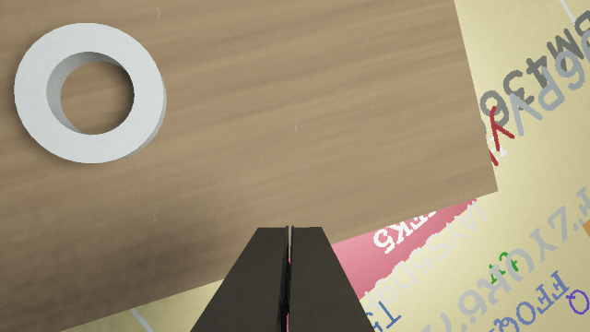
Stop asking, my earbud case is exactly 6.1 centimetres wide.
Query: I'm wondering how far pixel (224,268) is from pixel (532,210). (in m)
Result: 0.16 metres
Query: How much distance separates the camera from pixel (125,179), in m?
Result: 0.204 metres
